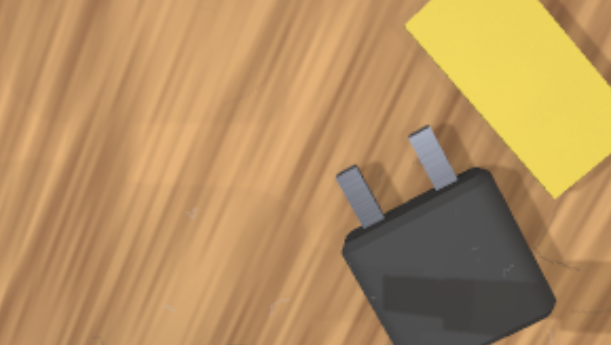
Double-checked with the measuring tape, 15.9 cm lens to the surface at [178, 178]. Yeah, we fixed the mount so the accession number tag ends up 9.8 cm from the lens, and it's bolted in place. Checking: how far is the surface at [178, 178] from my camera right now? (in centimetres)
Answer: 15.9 cm from the camera.
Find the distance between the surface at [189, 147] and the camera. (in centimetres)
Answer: The camera is 15.8 cm from the surface at [189, 147].
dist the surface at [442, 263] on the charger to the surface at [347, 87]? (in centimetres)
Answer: It comes to 3.9 cm.
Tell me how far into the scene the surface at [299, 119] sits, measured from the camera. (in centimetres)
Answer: That's 15.4 cm.
